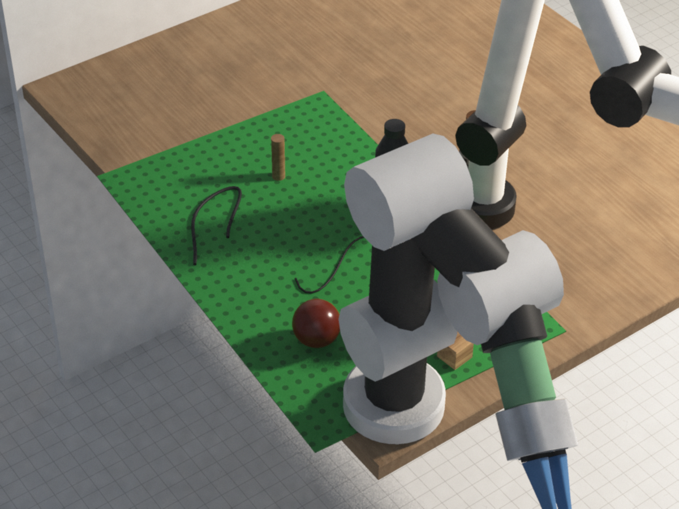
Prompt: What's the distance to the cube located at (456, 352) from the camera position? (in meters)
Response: 2.08

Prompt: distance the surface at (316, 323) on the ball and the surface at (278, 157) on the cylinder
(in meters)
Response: 0.36

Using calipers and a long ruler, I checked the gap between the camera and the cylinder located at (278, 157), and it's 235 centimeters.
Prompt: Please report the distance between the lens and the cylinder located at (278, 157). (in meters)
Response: 2.35

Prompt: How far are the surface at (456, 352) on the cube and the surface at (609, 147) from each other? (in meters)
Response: 0.54

